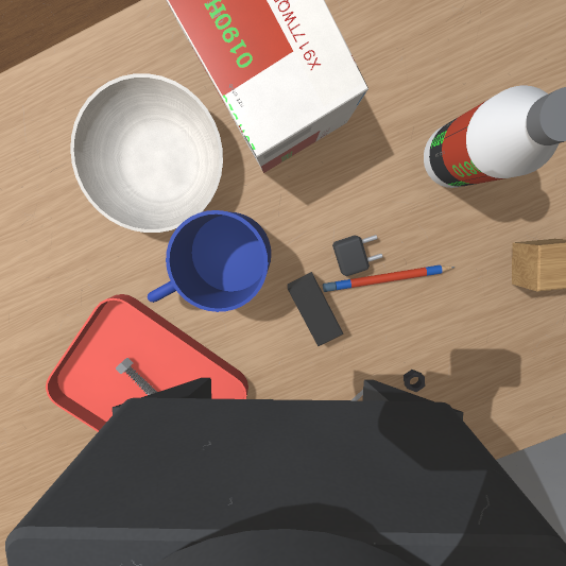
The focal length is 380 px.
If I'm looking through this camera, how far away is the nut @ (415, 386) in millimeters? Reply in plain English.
Depth: 399mm.
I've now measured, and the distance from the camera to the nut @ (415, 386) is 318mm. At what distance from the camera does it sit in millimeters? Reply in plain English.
Using the given value, 318mm.
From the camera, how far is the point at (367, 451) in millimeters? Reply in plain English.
62mm from the camera.
